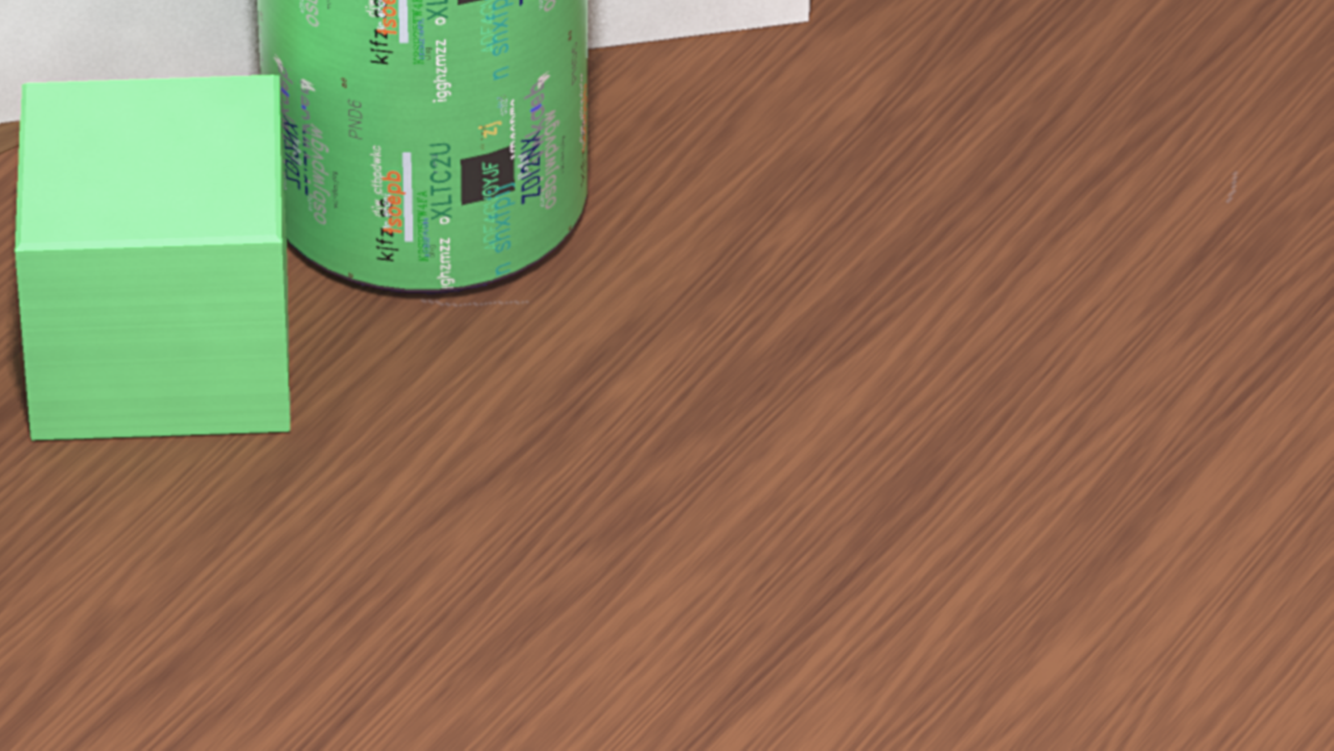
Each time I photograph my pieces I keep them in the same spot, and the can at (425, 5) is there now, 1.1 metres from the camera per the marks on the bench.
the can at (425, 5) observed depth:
1.1 metres
